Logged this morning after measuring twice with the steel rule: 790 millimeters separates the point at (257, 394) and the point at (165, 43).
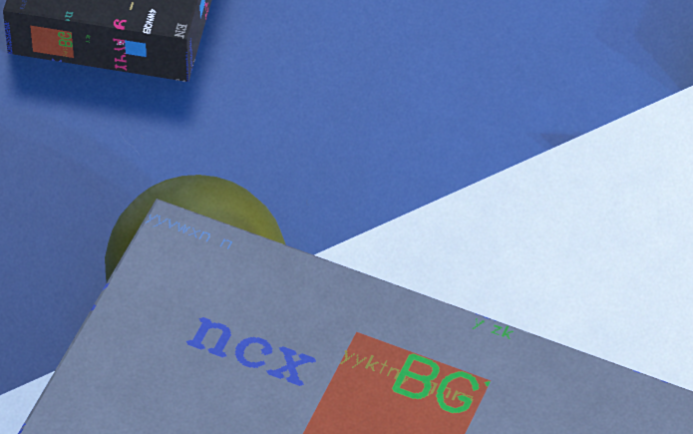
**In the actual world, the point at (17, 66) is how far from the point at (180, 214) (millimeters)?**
785

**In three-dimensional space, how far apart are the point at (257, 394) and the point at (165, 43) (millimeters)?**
790

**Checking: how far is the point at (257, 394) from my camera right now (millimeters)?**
748

